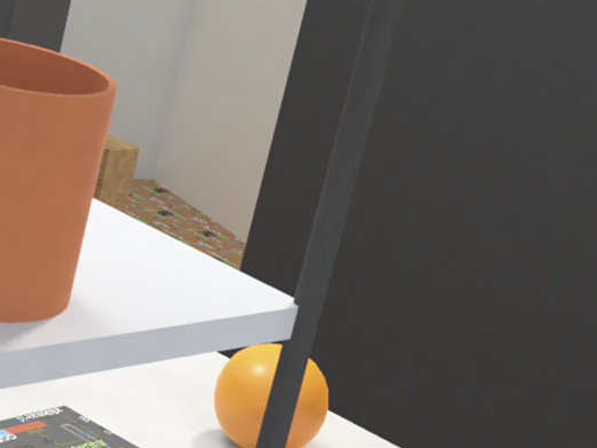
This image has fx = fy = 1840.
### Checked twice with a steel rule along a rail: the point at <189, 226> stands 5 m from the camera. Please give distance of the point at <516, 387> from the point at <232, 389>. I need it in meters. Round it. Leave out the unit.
0.44

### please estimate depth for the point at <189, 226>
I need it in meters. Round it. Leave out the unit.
5

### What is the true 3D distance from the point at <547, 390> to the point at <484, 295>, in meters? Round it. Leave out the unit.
0.1

